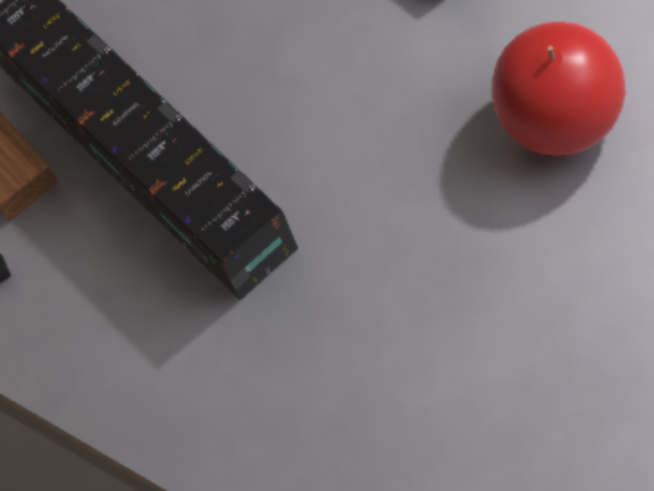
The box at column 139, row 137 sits 1.4 m from the camera.
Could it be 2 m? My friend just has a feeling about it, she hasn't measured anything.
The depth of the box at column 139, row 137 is 1.4 m.
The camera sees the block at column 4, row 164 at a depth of 1.4 m.
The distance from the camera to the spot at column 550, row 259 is 1.4 m.
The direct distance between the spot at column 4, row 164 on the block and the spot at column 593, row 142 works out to 0.3 m.
